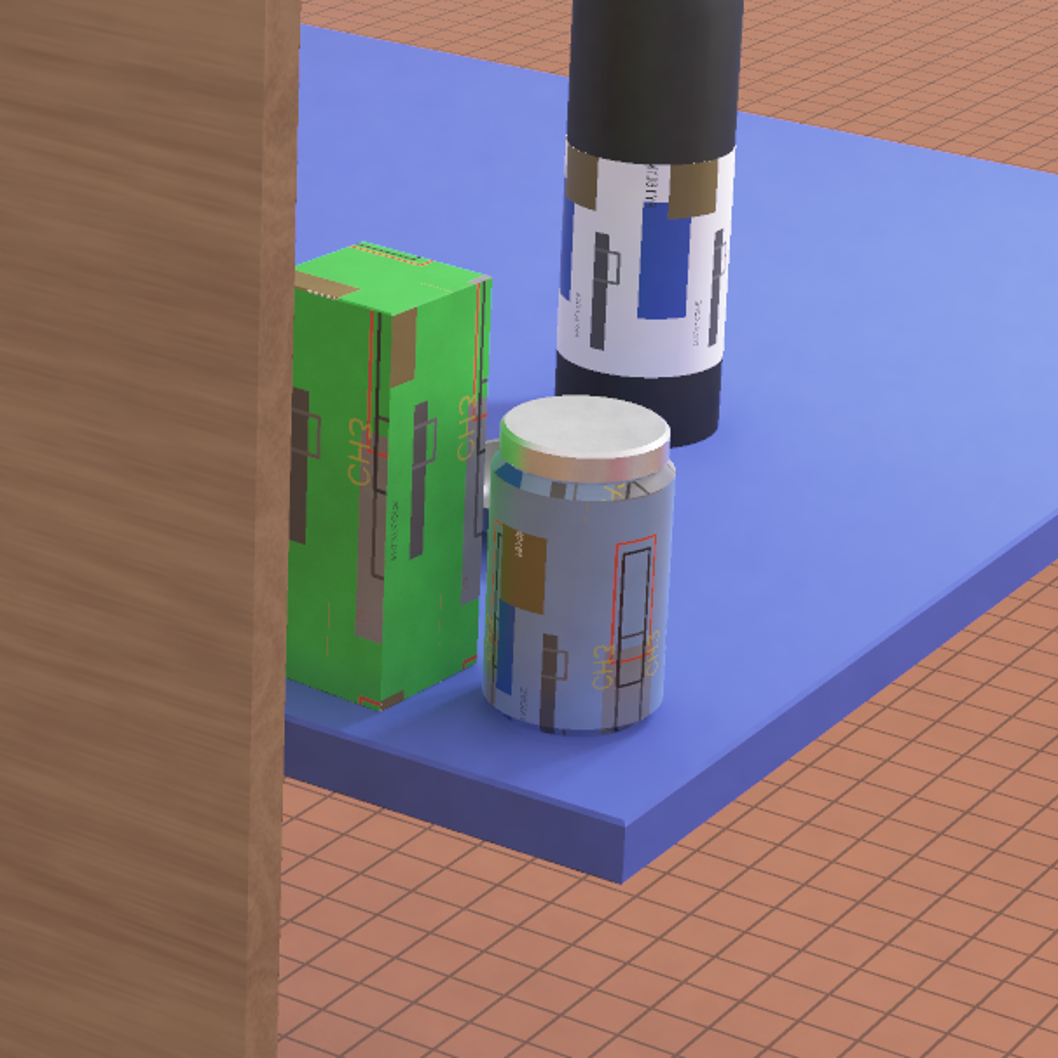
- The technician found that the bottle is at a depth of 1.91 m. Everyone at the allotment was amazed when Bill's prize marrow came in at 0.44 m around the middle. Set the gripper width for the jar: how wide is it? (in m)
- approximately 0.08 m
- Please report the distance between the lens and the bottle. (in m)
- 1.91 m
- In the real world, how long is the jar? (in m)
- approximately 0.14 m
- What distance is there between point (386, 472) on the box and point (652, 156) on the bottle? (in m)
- approximately 0.36 m
